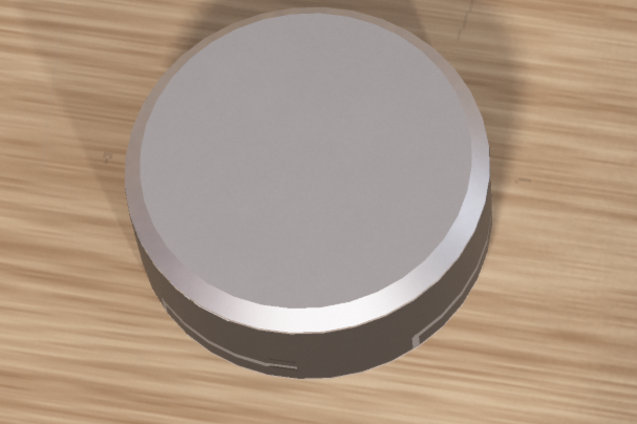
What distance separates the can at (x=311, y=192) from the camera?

73.1 centimeters.

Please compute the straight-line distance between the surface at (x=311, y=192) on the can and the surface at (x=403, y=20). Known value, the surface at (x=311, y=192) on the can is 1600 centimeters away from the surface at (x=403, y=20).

Roughly 7.7 centimeters. The 1600 centimeters figure must have the wrong number or unit.

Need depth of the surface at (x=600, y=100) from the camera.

77.6 centimeters.

